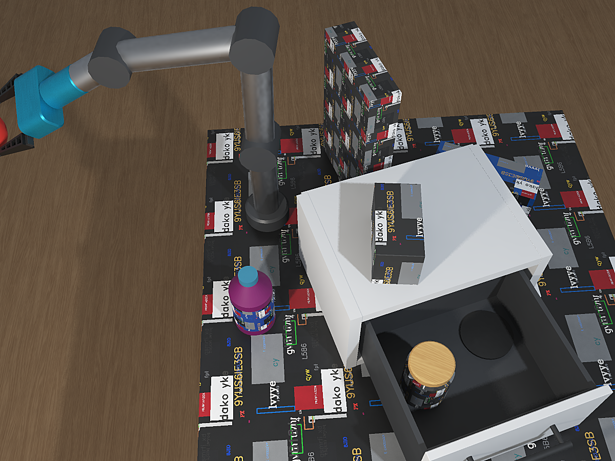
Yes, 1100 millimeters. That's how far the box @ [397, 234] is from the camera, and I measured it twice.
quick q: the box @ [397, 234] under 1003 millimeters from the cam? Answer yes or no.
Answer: no
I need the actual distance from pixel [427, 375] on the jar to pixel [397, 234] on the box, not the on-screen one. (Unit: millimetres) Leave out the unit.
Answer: 254
